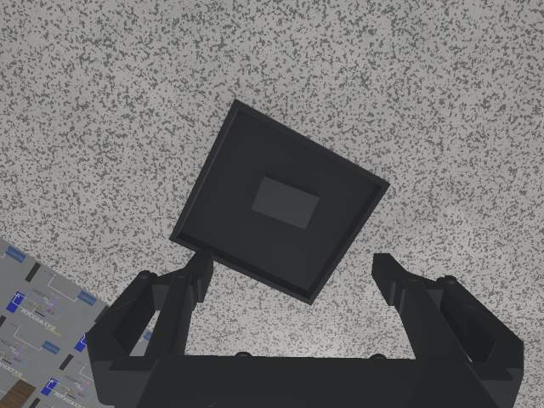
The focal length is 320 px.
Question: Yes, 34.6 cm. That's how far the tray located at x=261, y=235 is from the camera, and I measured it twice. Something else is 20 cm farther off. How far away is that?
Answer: 54.6 cm

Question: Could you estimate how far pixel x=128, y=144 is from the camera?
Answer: ~32.1 cm

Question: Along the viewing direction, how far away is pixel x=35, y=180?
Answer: ~33.3 cm

